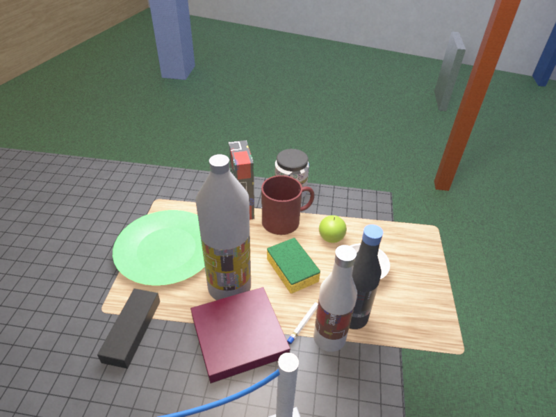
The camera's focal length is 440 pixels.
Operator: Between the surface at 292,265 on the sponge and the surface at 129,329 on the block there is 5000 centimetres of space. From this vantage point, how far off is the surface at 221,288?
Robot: Roughly 82 centimetres.
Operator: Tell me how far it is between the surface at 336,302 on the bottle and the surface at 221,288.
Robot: Just about 24 centimetres.
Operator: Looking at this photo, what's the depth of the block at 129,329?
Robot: Around 77.1 centimetres.
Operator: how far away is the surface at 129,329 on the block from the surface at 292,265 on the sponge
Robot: It looks closer to 32.7 centimetres, so I'd double-check that 5000 centimetres.
